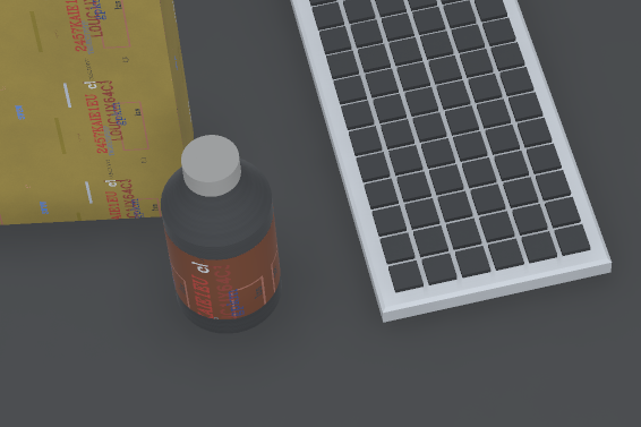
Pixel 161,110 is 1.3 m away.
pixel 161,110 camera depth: 1.3 m
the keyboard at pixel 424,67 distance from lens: 1.42 m
